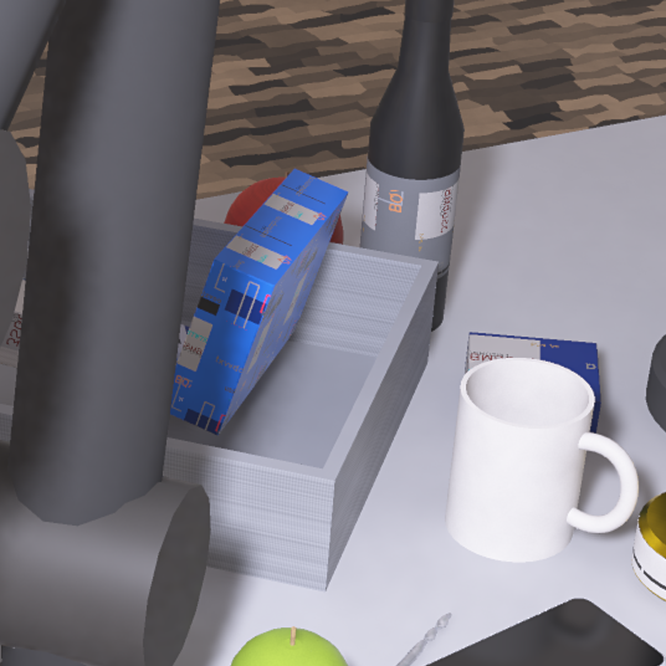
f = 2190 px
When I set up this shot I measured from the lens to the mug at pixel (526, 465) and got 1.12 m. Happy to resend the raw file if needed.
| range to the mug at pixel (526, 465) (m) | 1.12 |
